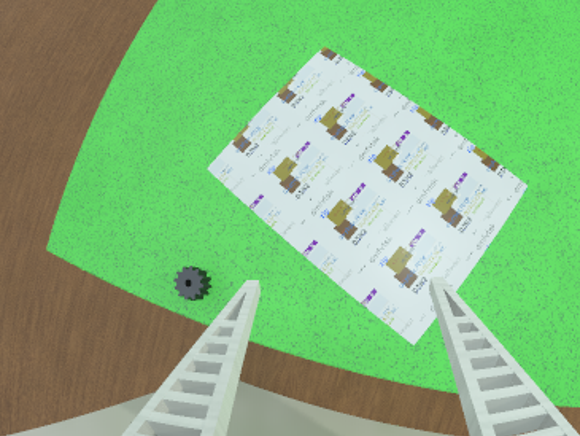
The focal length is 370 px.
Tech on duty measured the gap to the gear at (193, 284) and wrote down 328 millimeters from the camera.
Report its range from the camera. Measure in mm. 328 millimeters.
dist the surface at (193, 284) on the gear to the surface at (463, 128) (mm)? 292 millimeters.
